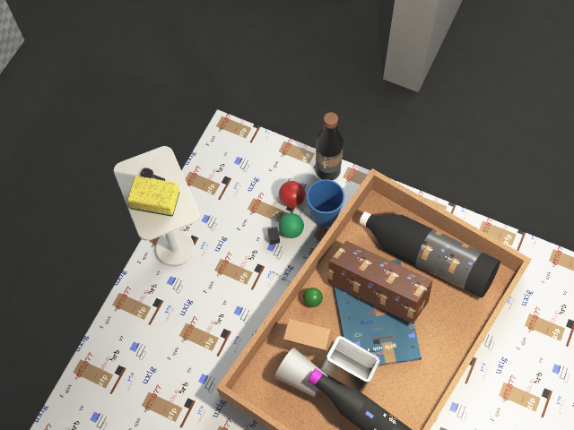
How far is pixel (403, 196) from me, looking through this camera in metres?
1.98 meters
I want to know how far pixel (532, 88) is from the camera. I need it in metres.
3.22 meters
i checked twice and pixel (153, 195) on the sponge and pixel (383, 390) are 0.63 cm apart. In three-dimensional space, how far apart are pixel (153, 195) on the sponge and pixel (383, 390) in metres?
About 0.63 meters, going by the photo. Is 0.63 cm a typo?
